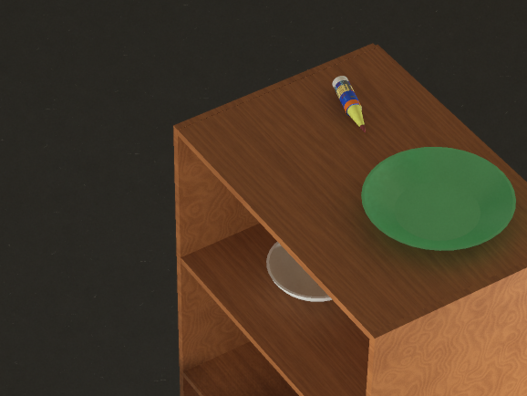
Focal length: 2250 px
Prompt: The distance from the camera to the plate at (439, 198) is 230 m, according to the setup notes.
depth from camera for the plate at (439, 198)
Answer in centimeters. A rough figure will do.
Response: About 233cm, going by the photo. Is 230 m a typo?

